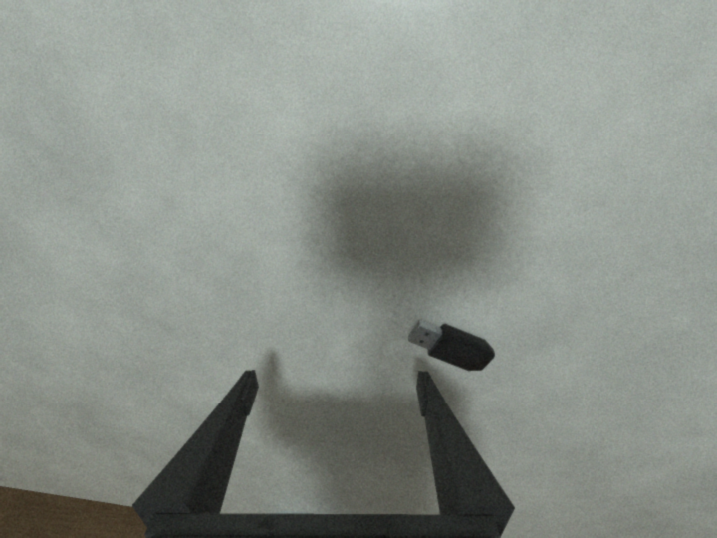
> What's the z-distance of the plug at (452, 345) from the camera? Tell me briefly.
That's 15.4 centimeters.
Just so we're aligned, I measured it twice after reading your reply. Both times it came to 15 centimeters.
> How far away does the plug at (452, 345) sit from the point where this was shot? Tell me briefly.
The camera is 15 centimeters from the plug at (452, 345).
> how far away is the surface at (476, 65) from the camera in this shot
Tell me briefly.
The depth is 10 centimeters.
